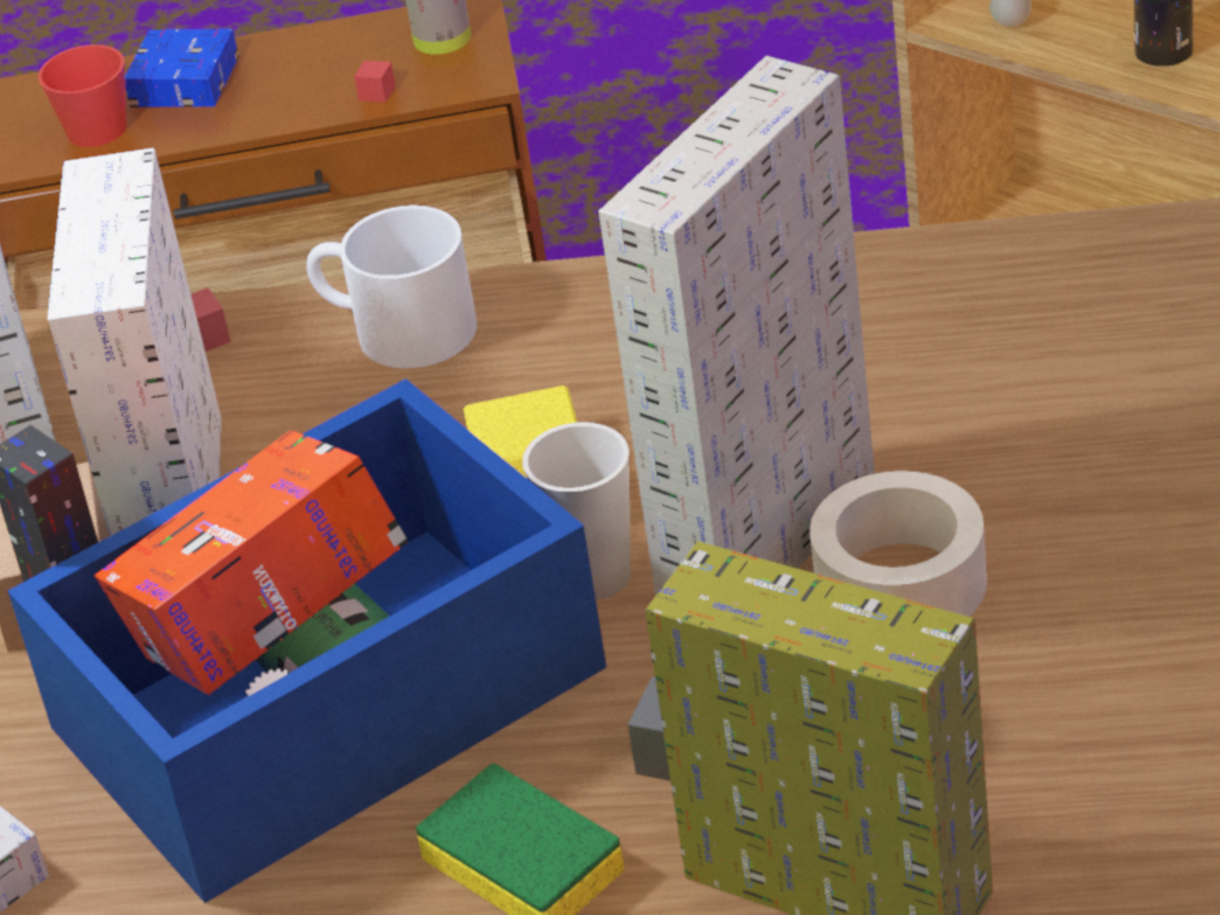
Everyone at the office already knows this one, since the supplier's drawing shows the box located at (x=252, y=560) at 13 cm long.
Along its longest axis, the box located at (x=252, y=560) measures 13 cm.
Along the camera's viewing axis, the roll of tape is 150 cm out.
